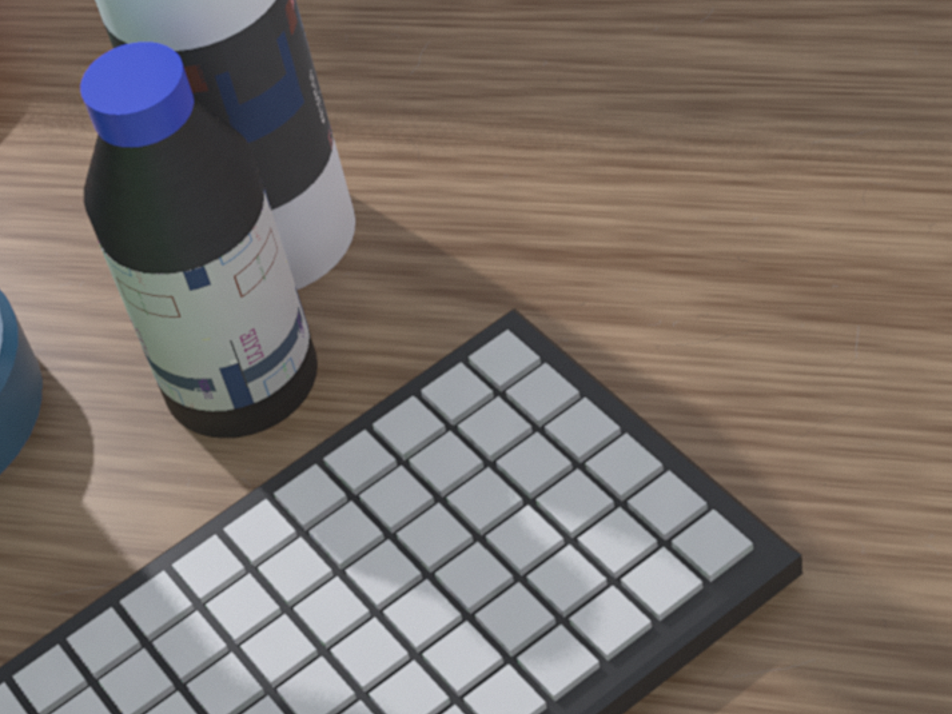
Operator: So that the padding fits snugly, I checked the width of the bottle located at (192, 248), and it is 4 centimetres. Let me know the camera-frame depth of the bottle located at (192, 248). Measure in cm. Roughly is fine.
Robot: 47 centimetres.
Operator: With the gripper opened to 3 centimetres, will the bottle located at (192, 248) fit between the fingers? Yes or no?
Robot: No.
